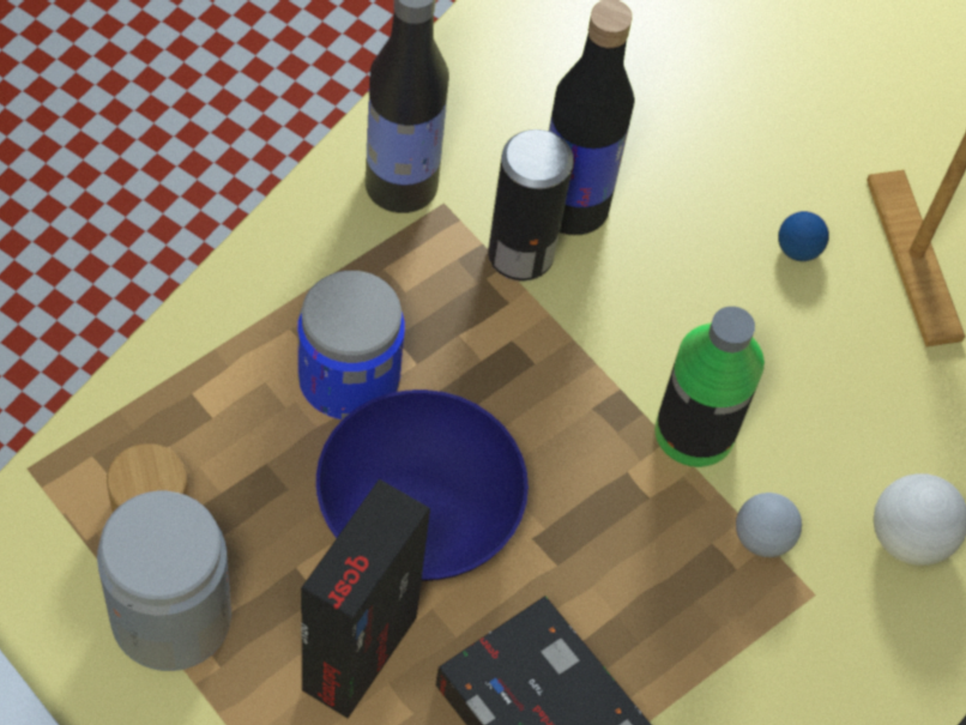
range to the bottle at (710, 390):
1.42 metres
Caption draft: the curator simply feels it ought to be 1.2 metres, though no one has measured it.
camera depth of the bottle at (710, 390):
1.42 metres
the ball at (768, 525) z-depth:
1.44 metres
